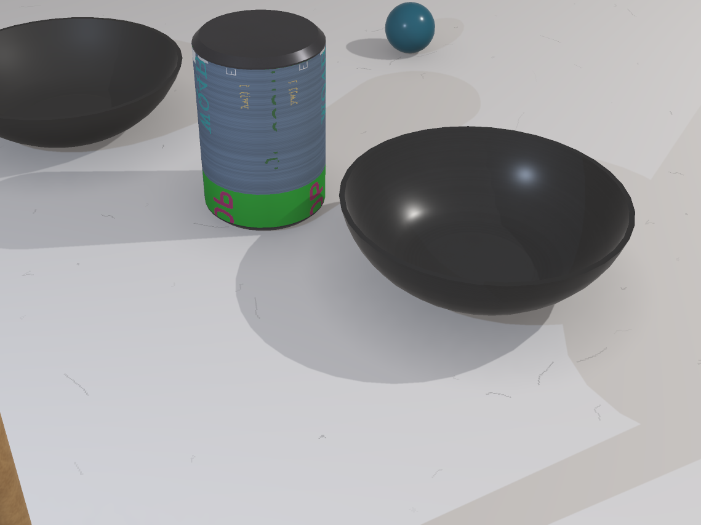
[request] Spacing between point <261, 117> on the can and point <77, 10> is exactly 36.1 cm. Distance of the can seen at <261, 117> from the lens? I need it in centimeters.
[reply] 47.4 cm
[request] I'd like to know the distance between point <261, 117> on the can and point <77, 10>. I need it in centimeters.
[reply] 36.1 cm
